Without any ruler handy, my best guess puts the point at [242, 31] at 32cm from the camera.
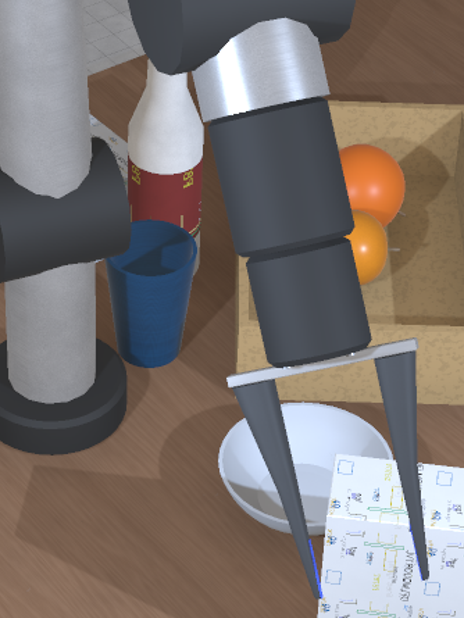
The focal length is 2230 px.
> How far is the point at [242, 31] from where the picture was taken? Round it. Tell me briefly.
The point at [242, 31] sits 112cm from the camera.
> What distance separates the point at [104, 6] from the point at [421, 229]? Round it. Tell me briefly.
A string stretched from the point at [104, 6] to the point at [421, 229] would measure 207cm.
